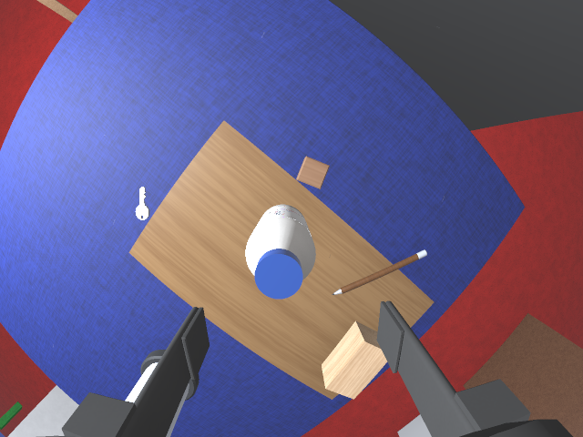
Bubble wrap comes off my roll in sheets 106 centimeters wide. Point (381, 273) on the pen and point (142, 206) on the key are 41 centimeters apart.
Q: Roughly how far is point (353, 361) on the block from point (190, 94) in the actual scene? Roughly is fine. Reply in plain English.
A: It comes to 50 centimeters.
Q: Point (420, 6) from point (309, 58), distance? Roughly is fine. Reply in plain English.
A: I get 50 centimeters.
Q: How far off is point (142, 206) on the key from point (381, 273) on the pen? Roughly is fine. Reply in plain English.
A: That's given as 41 centimeters.
